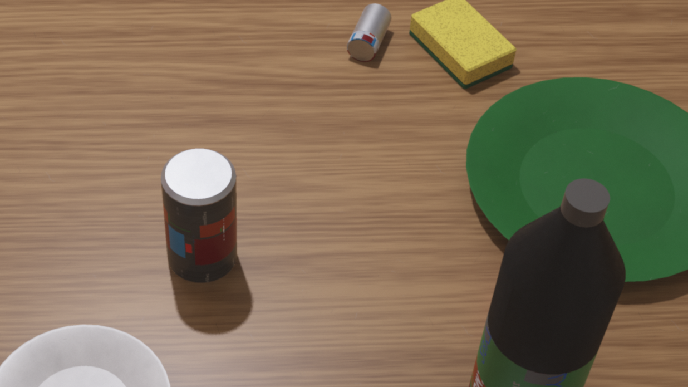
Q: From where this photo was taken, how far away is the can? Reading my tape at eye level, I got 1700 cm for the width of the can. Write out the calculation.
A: 1700 cm can't be right, so I'll go by the picture.
Real size ≈ 6.4 cm
Edge pixels: (164, 216), (236, 215)
Size in pixels = √((236 − 164)² + (216 − 215)²) = 72 px
Focal length ≈ 1240 px
Depth = focal length × real size / size in pixels = 1240 × 6.4 / 72 = 110.2 cm
